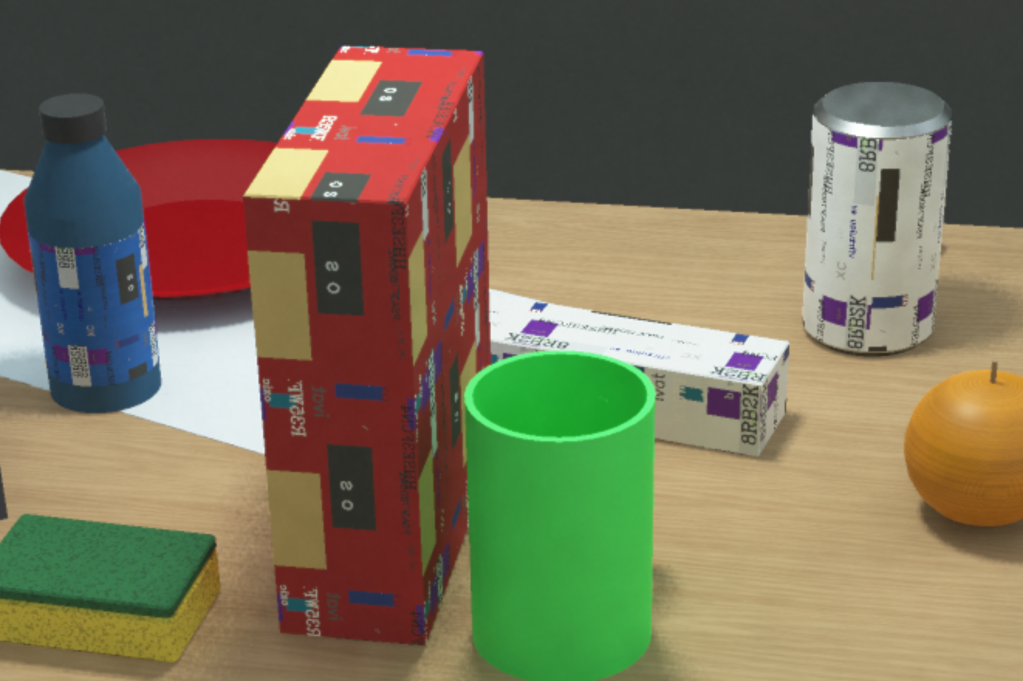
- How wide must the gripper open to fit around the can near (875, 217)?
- 64 millimetres
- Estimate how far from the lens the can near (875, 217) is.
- 1134 millimetres
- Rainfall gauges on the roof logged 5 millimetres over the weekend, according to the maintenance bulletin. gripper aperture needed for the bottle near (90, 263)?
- 54 millimetres
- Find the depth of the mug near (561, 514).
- 907 millimetres
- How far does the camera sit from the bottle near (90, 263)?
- 1112 millimetres
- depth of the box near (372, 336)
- 902 millimetres
